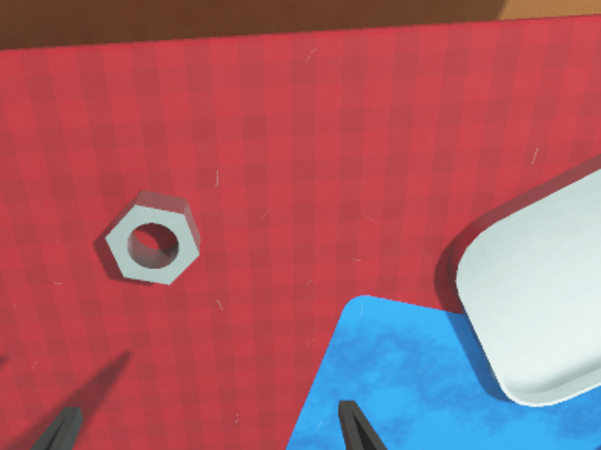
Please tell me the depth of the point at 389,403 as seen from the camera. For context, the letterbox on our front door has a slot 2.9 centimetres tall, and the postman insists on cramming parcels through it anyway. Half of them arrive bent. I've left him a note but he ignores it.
30.4 centimetres.

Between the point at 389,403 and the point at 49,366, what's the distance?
21 centimetres.

